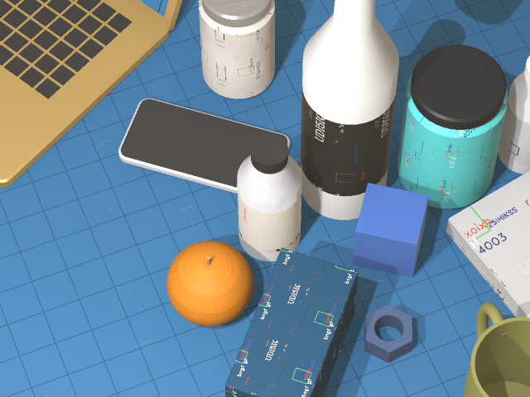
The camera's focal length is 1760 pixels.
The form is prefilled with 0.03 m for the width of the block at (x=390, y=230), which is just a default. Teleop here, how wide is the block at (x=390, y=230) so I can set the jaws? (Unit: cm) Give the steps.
Depth: about 145.5 cm
Edge pixels: (358, 223), (422, 236)
Size in pixels = sqrt((422 - 358)^2 + (236 - 223)^2) = 65 px
True size = depth * size in pixels / focal length = 145.5 * 65 / 1760 = 5.4 cm
